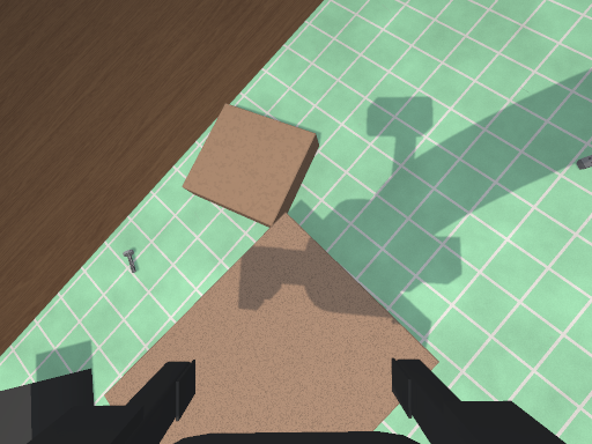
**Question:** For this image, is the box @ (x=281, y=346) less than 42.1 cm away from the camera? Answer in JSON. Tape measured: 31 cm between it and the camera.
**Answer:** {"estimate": true}

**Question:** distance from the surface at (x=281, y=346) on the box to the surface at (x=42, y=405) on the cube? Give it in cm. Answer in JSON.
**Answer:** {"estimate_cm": 26.2}

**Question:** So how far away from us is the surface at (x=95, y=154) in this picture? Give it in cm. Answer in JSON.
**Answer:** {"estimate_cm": 173}

